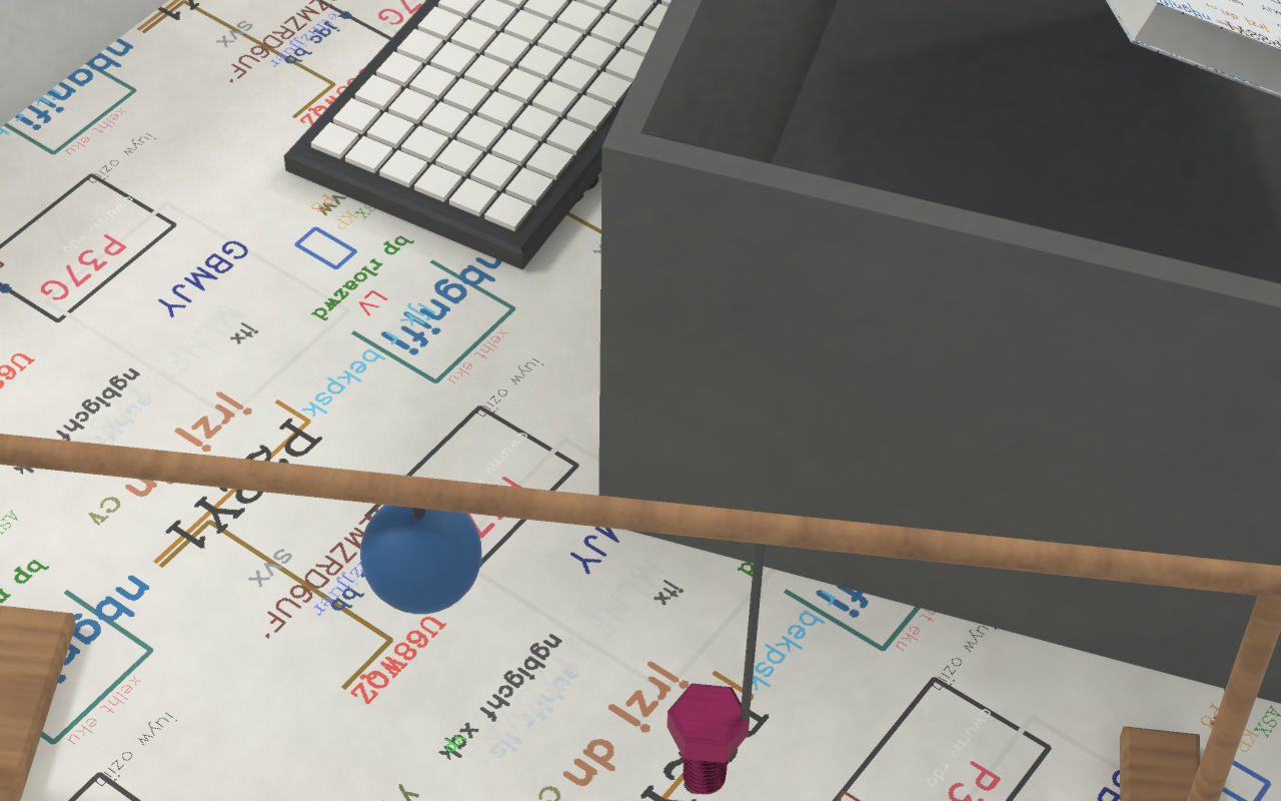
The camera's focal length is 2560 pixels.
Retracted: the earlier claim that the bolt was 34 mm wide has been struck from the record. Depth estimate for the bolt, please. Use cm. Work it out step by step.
Physical size ≈ 2.6 cm
Opposite edges: (678, 745), (749, 723)
Size in the image = √((749 - 678)² + (745 - 723)²) = 74 px
Distance = focal length · physical size / size in the image = 2560 · 2.6 / 74 = 89.9 cm
